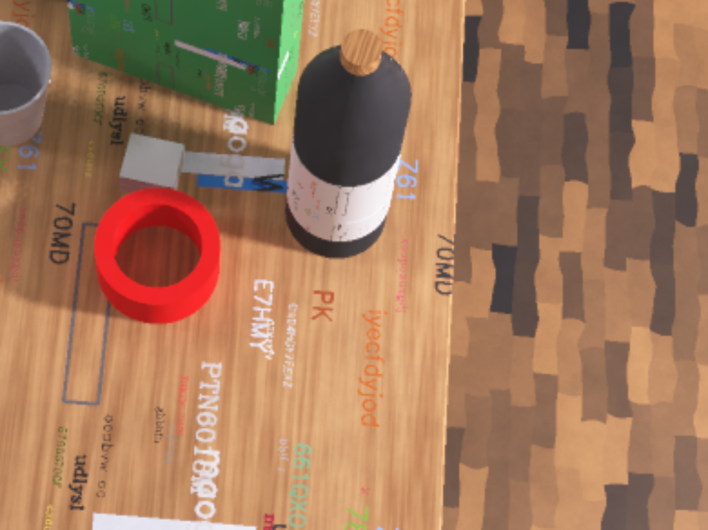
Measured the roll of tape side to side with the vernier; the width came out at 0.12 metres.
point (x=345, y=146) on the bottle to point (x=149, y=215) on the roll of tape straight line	0.3 metres.
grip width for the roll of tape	0.12 metres.
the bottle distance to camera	1.9 metres.
